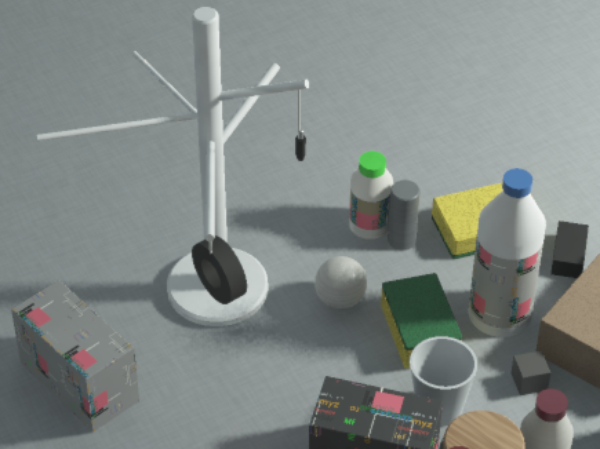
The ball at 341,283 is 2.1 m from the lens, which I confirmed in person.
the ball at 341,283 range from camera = 2.1 m.
